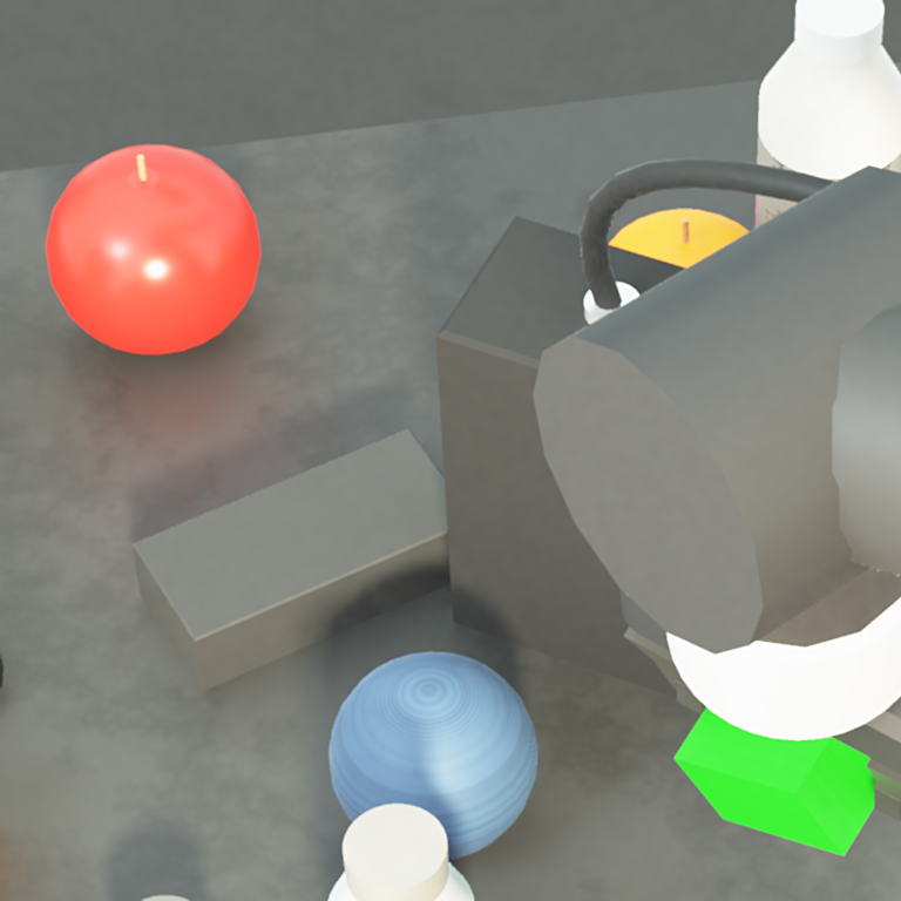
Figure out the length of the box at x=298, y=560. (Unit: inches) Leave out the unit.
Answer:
4.2
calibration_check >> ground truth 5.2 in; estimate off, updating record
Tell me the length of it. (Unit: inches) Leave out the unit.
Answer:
5.2
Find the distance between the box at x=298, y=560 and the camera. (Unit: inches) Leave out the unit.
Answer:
57.8
